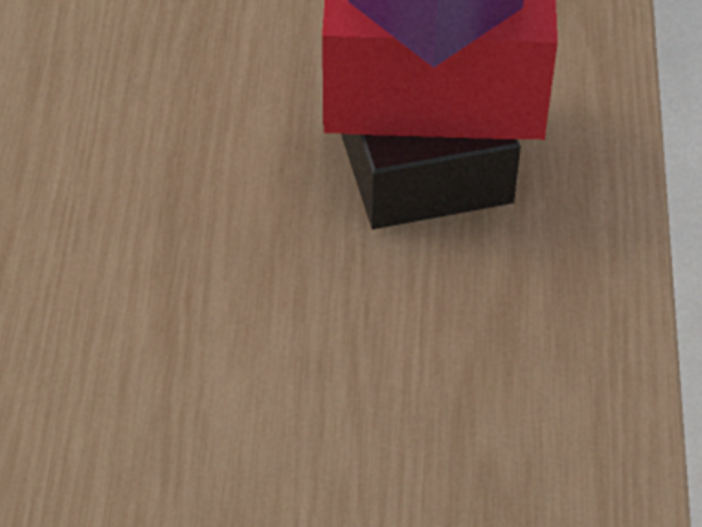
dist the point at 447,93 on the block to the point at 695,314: 39.3 inches
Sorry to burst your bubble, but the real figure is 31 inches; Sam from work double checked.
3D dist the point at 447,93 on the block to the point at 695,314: 31 inches
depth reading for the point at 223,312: 19.9 inches
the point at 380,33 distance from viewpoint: 19 inches
